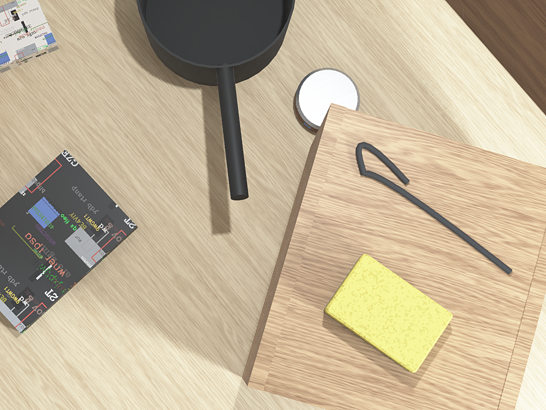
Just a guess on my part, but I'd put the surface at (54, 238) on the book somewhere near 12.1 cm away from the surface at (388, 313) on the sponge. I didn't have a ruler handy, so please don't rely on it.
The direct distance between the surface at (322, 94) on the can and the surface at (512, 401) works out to 49.2 cm.
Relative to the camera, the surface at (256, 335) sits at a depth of 141.5 cm.
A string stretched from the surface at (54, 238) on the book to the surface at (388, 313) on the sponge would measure 50 cm.
